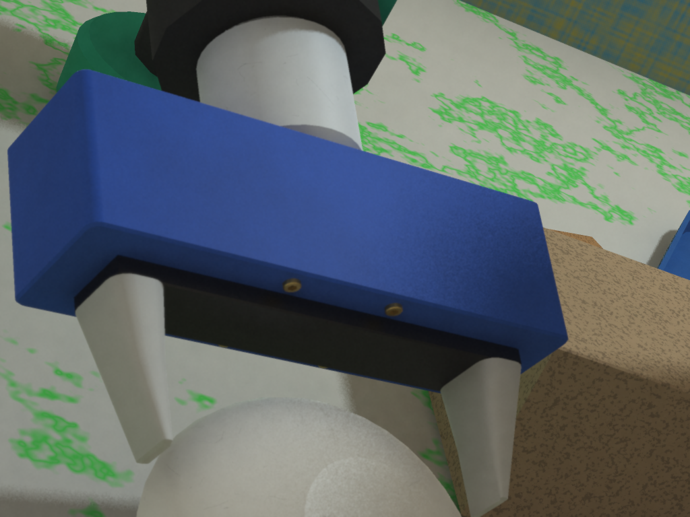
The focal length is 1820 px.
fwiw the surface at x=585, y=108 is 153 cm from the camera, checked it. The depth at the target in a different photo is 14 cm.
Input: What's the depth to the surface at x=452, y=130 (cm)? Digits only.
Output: 134
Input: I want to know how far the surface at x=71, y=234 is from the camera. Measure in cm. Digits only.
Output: 60
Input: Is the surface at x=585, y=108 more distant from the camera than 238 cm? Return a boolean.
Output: False
